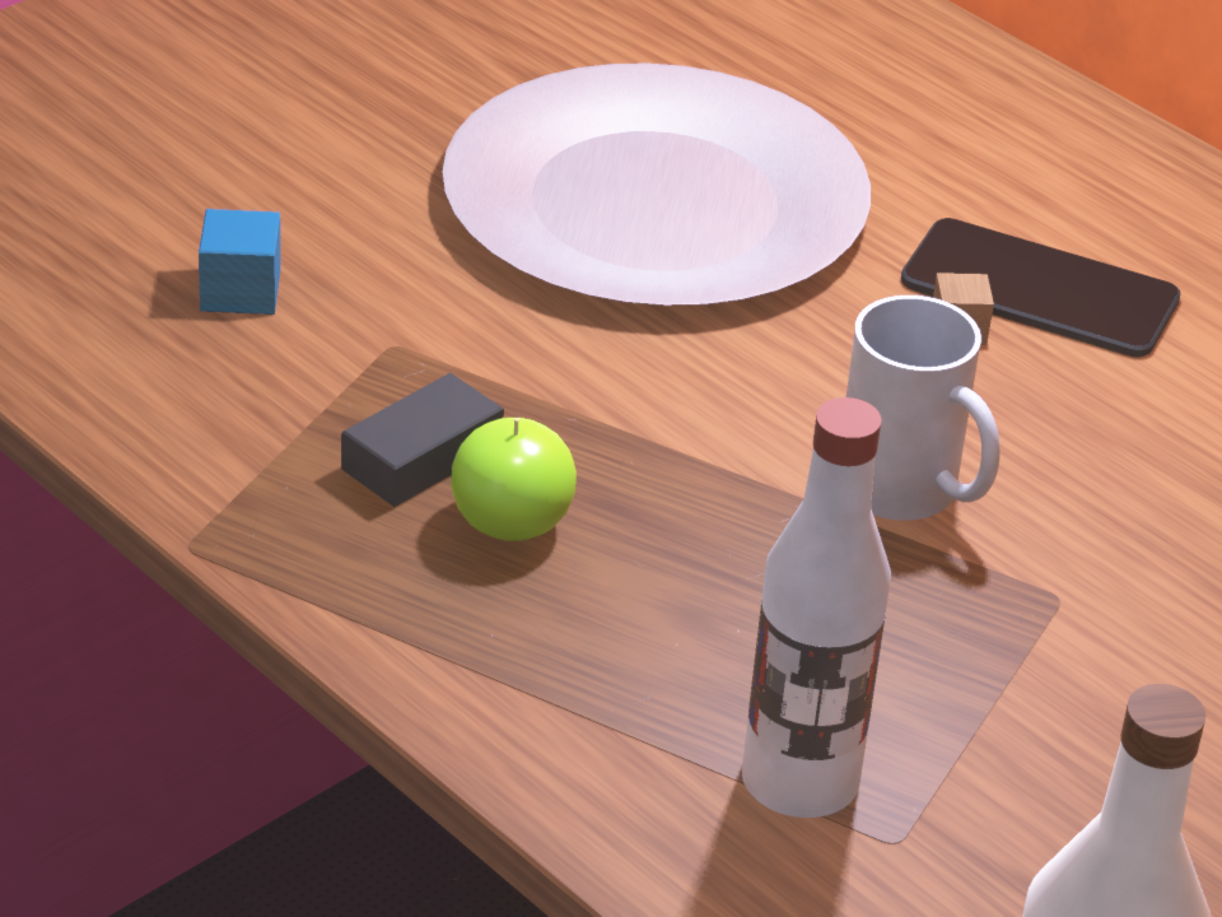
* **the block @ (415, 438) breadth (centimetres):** 5
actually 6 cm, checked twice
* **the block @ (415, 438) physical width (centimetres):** 6
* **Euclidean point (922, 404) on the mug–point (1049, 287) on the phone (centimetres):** 30
